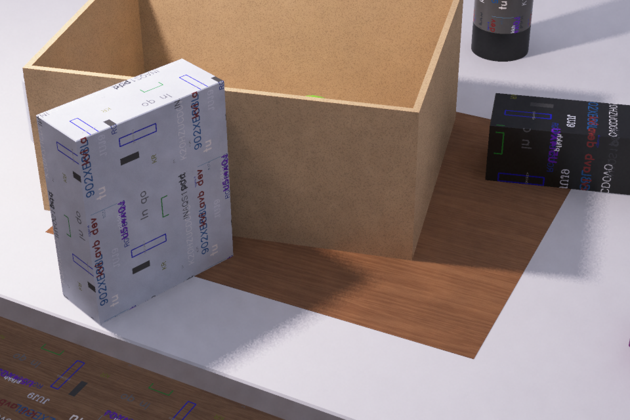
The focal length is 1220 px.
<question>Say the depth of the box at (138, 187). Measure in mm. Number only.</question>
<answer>1104</answer>
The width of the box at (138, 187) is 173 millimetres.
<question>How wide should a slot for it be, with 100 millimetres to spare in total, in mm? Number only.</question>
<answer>273</answer>
